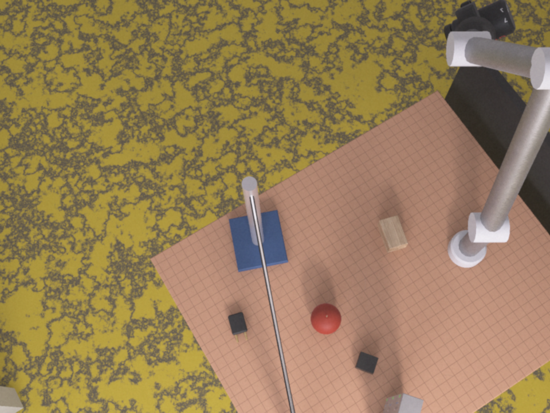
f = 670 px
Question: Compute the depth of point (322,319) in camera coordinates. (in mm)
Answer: 1321 millimeters.

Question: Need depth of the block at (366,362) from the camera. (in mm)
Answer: 1325 millimeters.

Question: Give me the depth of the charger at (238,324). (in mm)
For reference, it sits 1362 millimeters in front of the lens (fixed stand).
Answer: 1362 millimeters.

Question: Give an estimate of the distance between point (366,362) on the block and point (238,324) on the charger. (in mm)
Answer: 268 millimeters.

